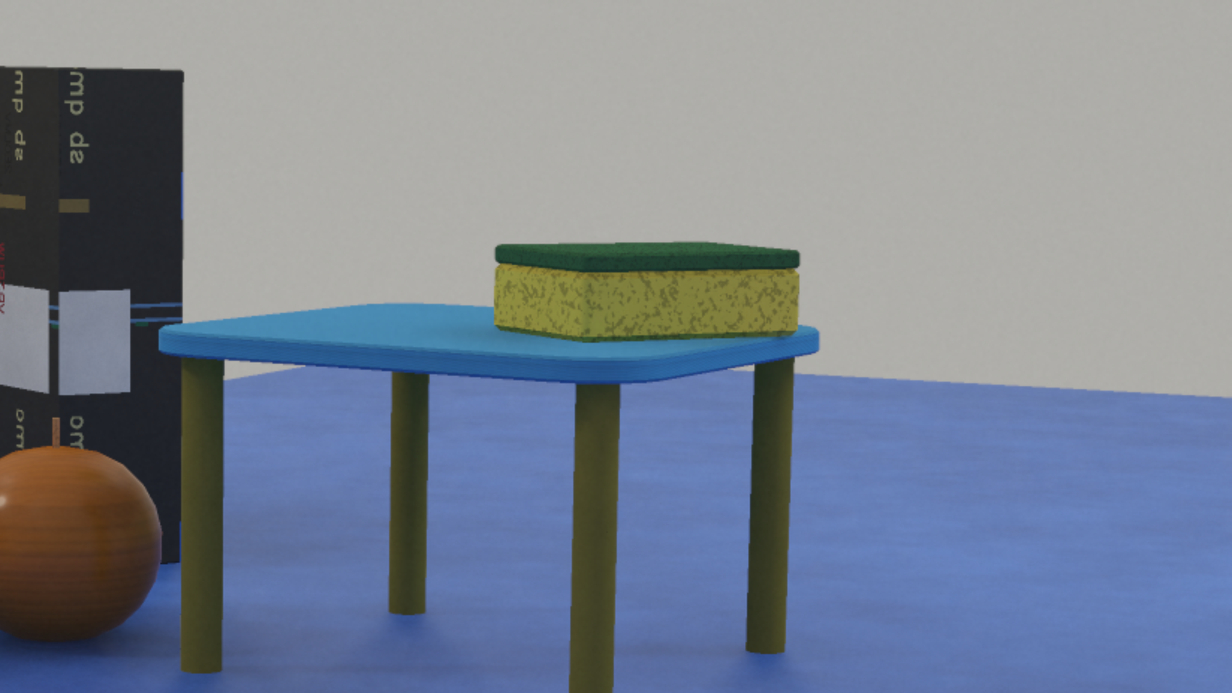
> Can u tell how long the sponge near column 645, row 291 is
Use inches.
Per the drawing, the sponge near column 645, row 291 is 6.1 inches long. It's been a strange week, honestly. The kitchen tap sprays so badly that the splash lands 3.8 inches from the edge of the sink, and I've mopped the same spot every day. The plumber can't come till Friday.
6.1
